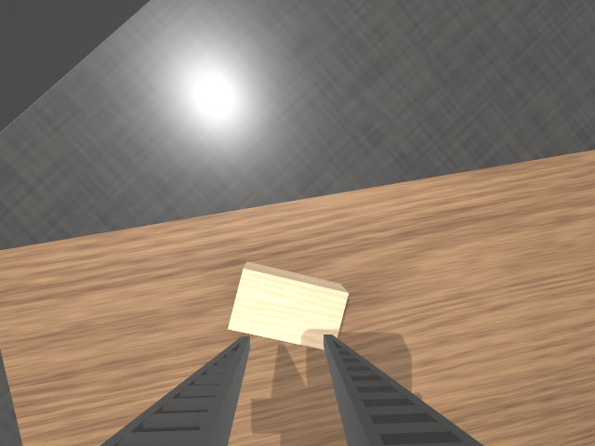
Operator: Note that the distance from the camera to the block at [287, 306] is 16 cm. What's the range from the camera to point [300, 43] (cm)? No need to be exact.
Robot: 18 cm
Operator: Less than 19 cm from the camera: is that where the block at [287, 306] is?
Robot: Yes
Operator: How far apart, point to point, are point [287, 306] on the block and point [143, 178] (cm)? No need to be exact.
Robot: 12 cm
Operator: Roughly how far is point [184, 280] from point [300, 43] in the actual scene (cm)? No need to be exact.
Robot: 17 cm
